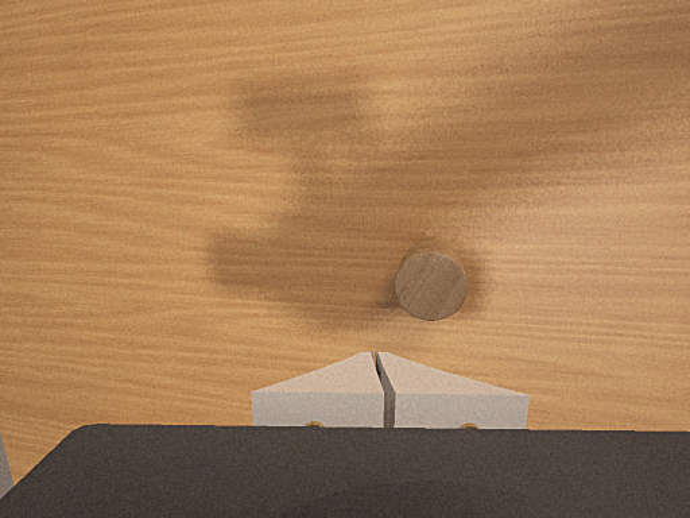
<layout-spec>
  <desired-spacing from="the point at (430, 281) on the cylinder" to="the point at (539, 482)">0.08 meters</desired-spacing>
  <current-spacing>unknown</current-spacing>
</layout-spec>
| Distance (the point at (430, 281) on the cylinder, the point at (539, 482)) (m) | 0.11 |
